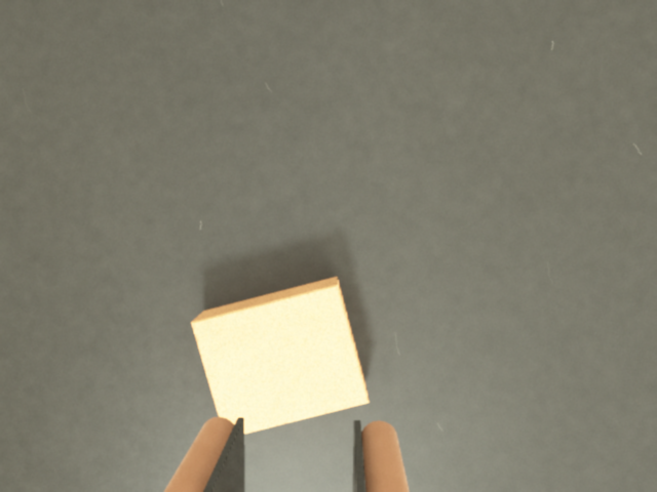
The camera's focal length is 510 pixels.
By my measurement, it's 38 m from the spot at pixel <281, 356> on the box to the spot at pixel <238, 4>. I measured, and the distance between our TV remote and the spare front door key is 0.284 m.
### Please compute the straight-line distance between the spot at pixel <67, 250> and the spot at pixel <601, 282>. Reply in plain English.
The distance is about 0.288 m.

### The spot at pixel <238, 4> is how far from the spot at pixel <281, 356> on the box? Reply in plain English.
About 0.181 m, going by the photo. Is 38 m a typo?

